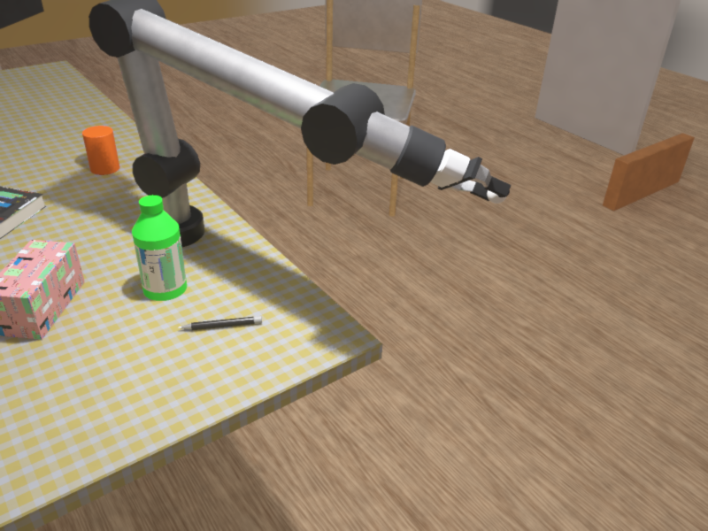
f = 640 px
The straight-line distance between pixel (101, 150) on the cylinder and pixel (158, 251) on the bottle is 17.2 inches.
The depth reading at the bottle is 34.3 inches.
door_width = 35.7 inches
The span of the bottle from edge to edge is 2.4 inches.
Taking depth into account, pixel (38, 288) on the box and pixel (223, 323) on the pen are 9.3 inches apart.
